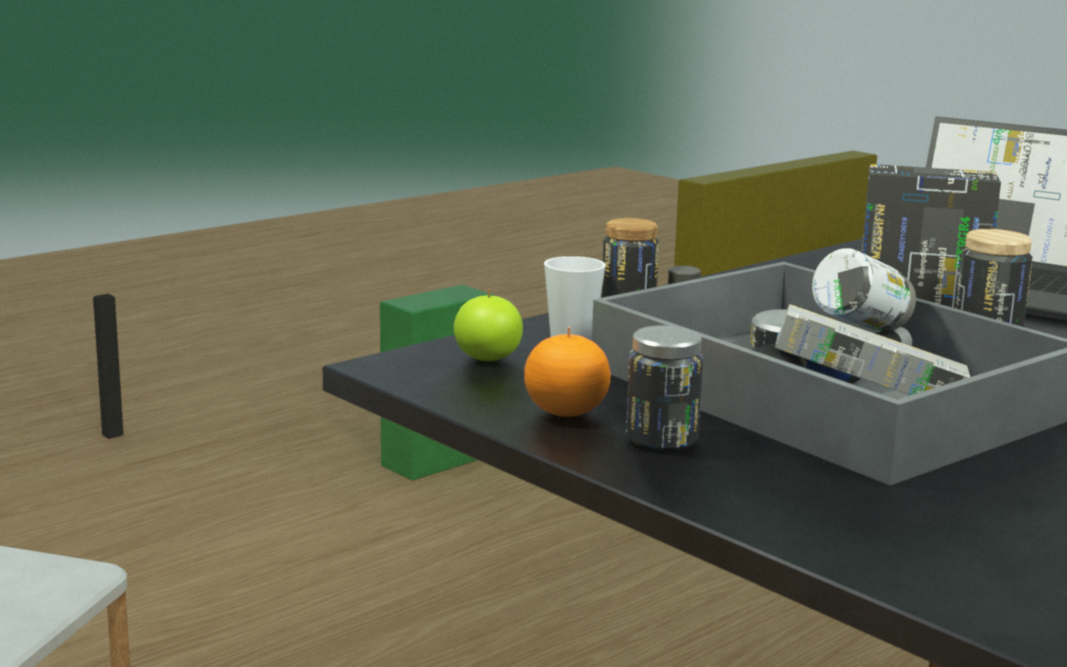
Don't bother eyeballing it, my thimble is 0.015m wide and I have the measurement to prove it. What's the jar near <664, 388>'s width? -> 0.07m
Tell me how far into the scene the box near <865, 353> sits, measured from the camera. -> 1.4m
